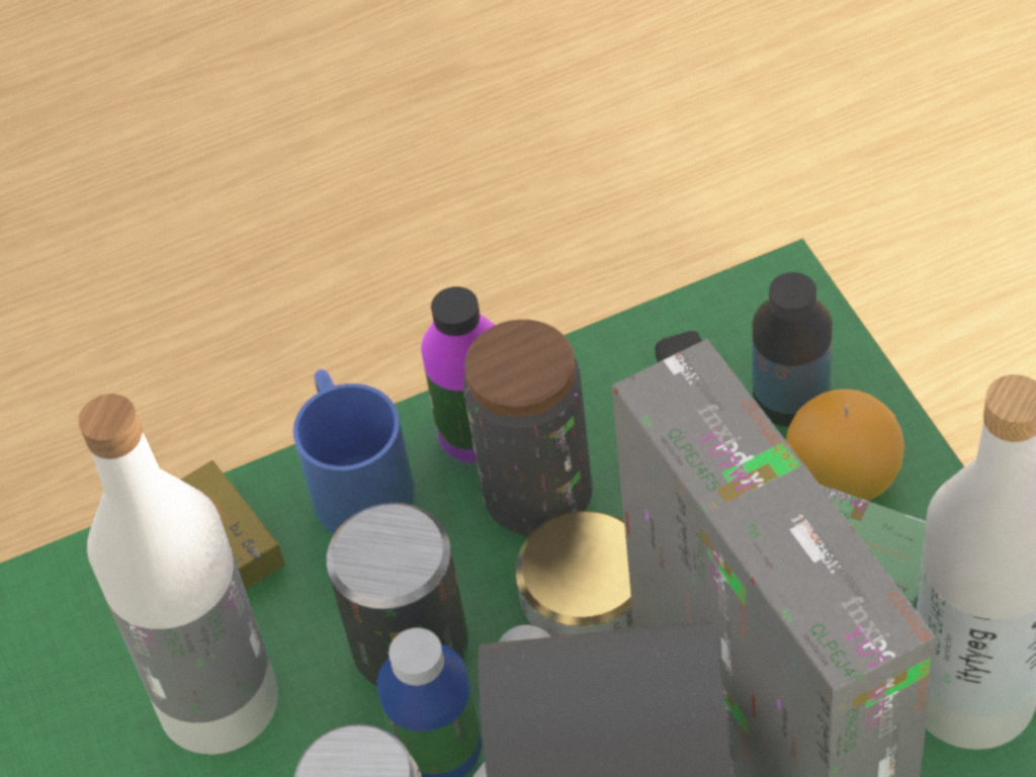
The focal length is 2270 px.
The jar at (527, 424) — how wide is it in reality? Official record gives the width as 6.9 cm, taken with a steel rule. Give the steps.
Actual size ≈ 6.9 cm (as stated)
There's nothing to calculate: the width is 6.9 cm.
